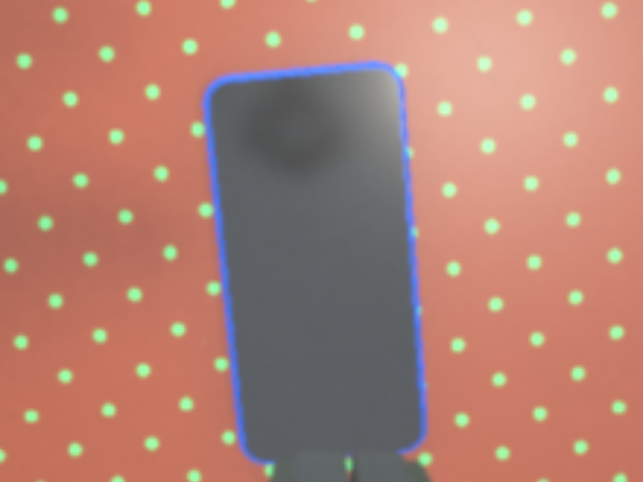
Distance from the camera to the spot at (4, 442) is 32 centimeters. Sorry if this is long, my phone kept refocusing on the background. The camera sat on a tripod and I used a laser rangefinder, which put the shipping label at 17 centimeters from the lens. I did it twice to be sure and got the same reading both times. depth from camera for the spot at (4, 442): 32 centimeters
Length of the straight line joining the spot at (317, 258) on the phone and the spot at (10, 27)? roughly 13.8 centimeters
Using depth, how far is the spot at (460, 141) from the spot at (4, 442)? roughly 20.9 centimeters
